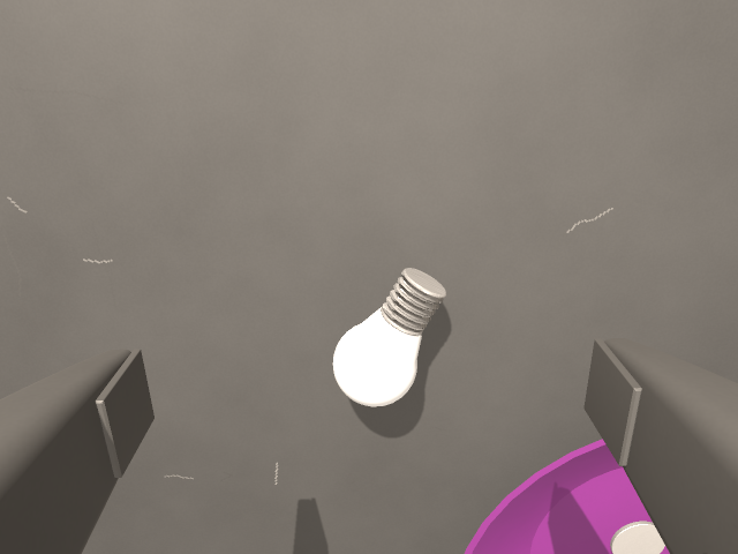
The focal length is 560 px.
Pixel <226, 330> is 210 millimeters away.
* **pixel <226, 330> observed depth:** 210 millimeters.
